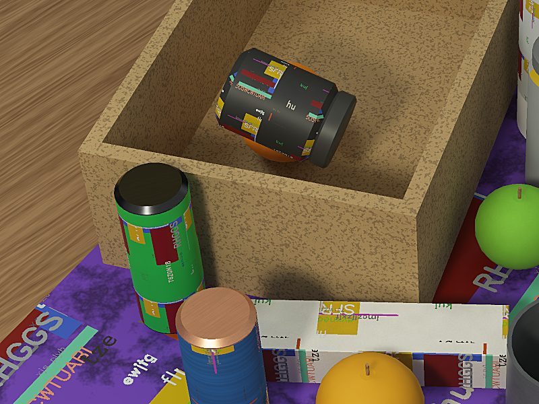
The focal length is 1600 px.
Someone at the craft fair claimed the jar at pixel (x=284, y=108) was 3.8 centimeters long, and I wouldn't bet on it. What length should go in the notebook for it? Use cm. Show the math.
Distance ≈ 121.0 cm
Endpoints: (226, 82), (343, 134)
Apparent size = √((343 − 226)² + (134 − 82)²) = 128 px
Real size = distance × apparent size / focal length = 121.0 × 128 / 1600 = 9.7 cm
